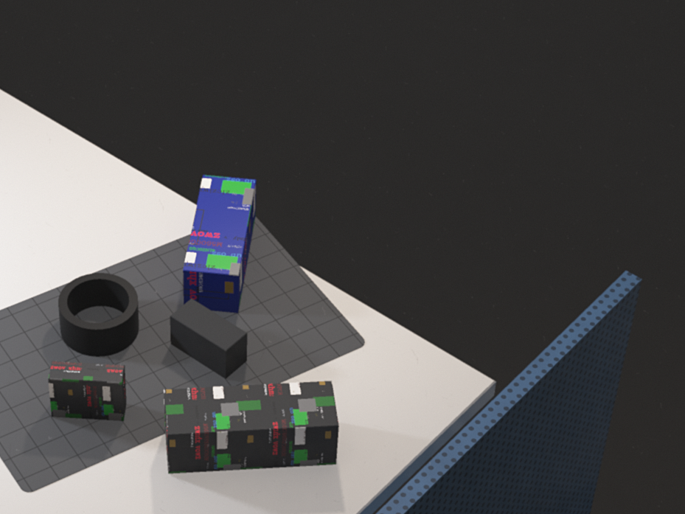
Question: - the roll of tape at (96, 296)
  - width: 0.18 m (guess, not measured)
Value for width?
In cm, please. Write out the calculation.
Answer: Depth ≈ 232.8 cm
Opposite edges: (59, 316), (138, 313)
Size in pixels = sqrt((138 - 59)^2 + (316 - 313)^2) = 79 px
Focal length ≈ 1920 px
True size = depth * size in pixels / focal length = 232.8 * 79 / 1920 = 9.6 cm
